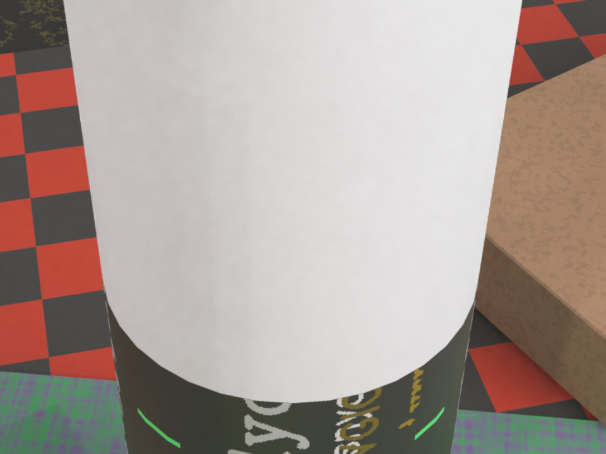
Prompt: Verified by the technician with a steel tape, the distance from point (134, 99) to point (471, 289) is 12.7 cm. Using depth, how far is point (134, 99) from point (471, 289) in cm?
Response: 12.7 cm

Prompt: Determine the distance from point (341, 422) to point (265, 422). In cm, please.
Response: 2.2 cm

